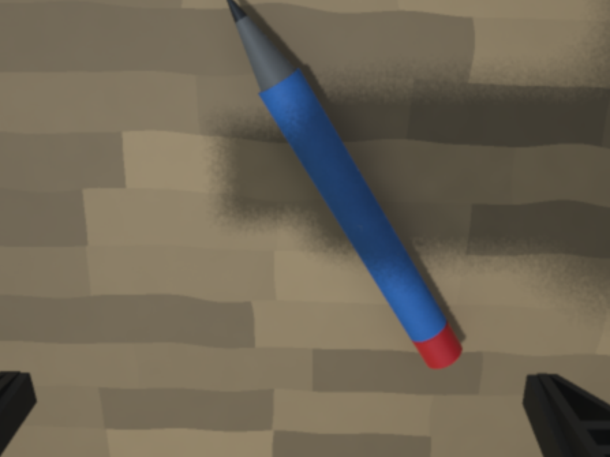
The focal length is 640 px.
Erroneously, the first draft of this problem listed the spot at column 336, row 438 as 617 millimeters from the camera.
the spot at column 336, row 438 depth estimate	248 millimeters
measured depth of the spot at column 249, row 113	205 millimeters
